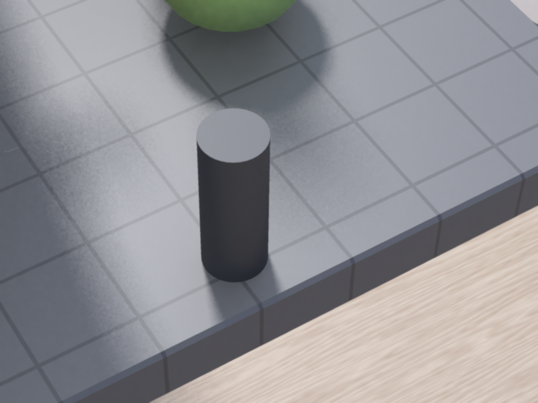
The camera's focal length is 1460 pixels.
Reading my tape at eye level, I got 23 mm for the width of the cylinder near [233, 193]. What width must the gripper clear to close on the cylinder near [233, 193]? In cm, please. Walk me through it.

Physical span = 2.3 cm (your figure)
Answer: 2.3 cm
